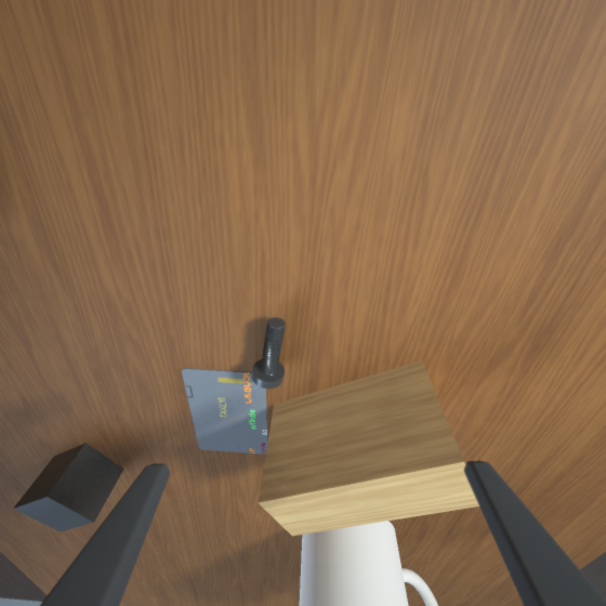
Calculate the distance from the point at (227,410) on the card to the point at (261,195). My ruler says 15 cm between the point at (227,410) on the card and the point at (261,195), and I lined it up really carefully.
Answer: A string stretched from the point at (227,410) on the card to the point at (261,195) would measure 15 cm.
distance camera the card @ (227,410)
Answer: The card @ (227,410) is at a depth of 21 cm.
